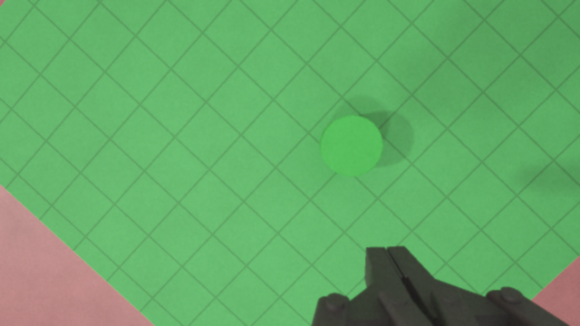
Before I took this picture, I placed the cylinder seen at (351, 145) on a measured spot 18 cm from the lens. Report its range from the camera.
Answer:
18 cm.
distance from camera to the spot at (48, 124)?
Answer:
21 cm.
